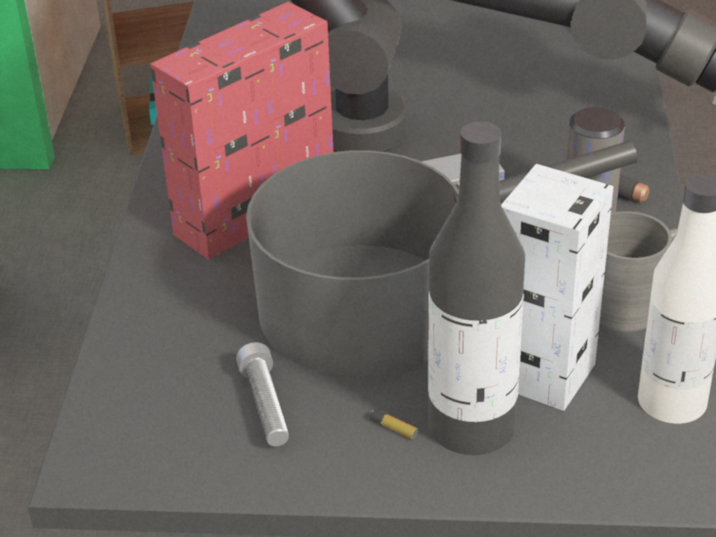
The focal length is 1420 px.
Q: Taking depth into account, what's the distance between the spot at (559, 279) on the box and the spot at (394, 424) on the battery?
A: 19.4 cm or so.
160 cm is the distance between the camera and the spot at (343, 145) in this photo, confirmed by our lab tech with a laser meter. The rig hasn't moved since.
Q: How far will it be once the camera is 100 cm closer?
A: Going by the figure you gave, it's 60 cm.
